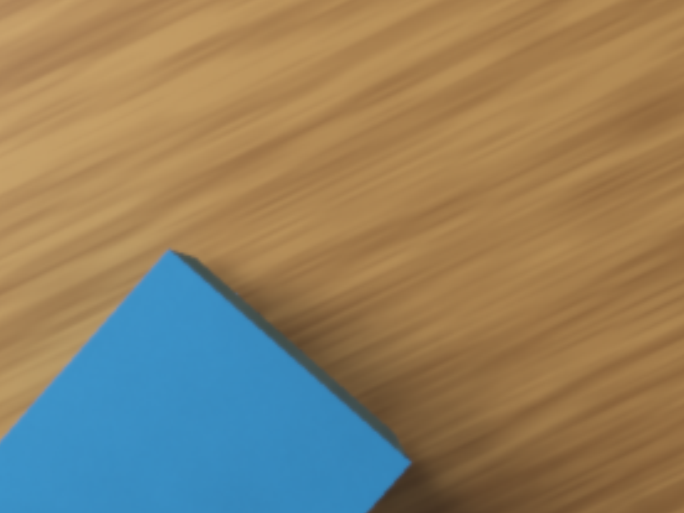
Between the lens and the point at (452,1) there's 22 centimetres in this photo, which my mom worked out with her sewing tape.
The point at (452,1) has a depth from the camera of 22 centimetres.
